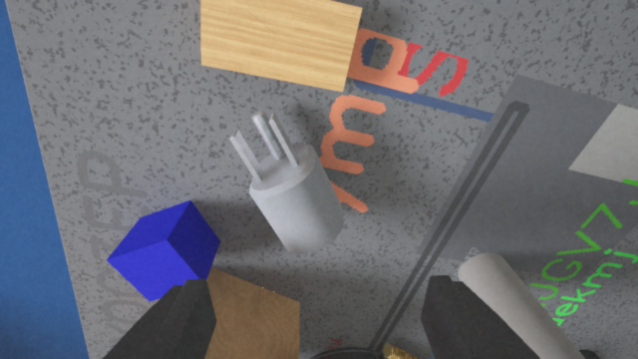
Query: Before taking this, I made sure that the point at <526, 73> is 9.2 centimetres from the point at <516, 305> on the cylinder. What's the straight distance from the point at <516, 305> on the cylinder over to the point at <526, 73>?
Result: 9.2 centimetres
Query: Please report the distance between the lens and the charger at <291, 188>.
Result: 8.4 centimetres
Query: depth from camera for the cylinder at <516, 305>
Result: 11.9 centimetres
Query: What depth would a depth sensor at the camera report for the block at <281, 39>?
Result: 8.1 centimetres
